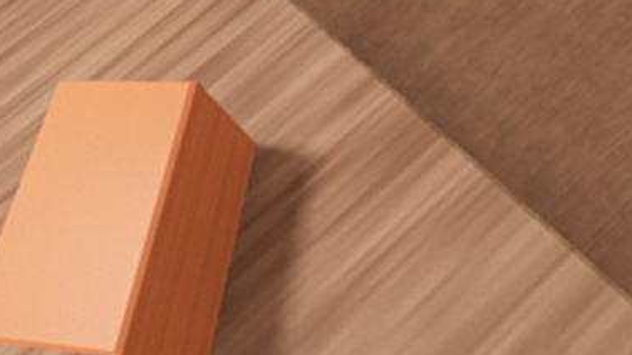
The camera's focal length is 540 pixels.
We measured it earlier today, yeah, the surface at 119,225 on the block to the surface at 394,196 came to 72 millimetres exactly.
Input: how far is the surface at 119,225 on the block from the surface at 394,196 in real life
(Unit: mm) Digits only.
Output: 72
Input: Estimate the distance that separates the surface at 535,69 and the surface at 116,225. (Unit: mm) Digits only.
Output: 1166
